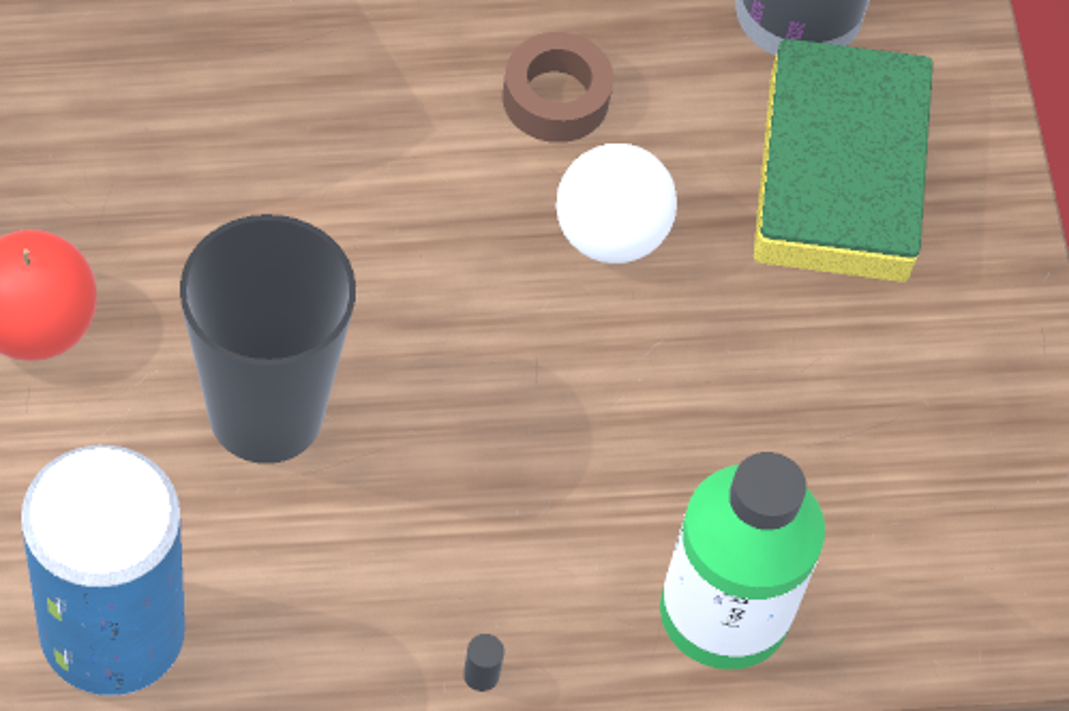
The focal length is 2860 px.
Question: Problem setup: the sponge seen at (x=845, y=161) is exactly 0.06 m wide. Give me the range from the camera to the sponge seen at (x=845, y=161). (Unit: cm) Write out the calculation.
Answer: Physical size = 6.0 cm (as stated)
Endpoints: (763, 152), (923, 167)
Apparent size = sqrt((923 - 763)^2 + (167 - 152)^2) = 161 px
Distance = focal length * physical size / apparent size = 2860 * 6.0 / 161 = 106.6 cm
